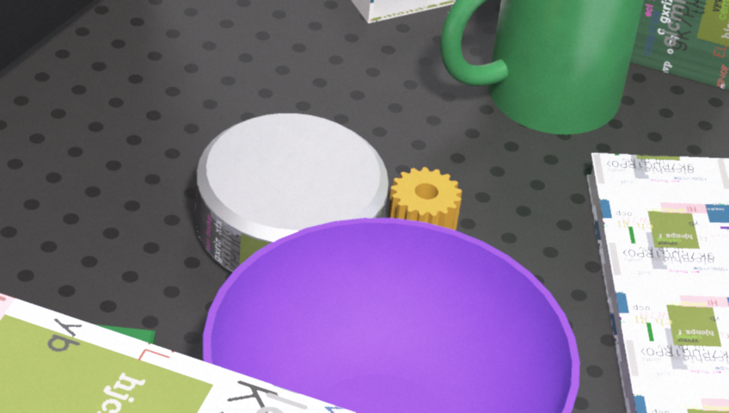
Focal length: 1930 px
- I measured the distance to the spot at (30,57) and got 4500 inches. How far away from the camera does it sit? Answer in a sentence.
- I think there's been a mix-up: it looks like 37.4 inches, not 4500 inches.
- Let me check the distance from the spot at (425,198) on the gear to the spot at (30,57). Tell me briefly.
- Roughly 8.5 inches.
